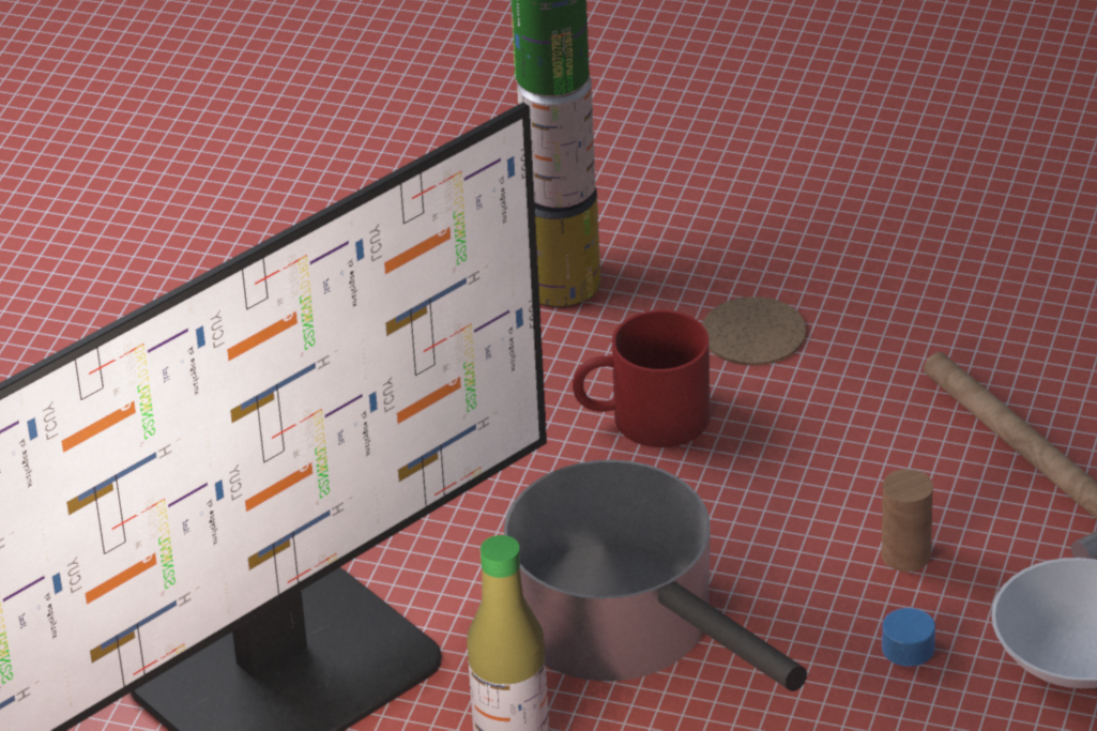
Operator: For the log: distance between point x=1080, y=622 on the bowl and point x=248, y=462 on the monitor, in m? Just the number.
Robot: 0.71
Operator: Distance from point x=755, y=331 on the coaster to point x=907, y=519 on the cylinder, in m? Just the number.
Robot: 0.35
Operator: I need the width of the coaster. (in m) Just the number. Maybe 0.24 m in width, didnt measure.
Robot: 0.09
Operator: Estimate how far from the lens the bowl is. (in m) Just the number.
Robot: 3.2
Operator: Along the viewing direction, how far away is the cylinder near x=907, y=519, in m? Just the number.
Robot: 3.22
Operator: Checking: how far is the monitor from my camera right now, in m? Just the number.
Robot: 3.02
